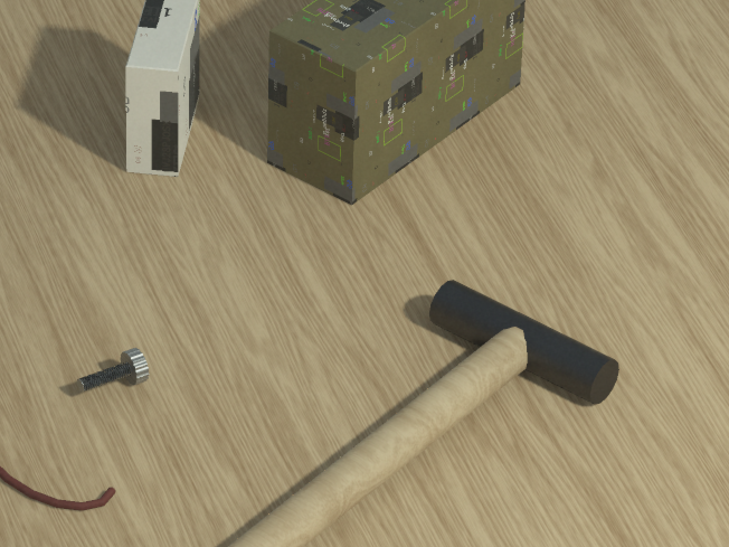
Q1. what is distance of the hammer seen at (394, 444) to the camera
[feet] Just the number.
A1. 7.4

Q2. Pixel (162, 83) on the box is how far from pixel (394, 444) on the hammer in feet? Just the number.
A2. 1

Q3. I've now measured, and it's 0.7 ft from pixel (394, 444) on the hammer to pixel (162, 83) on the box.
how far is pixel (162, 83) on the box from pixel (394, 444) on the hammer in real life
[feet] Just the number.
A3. 0.7

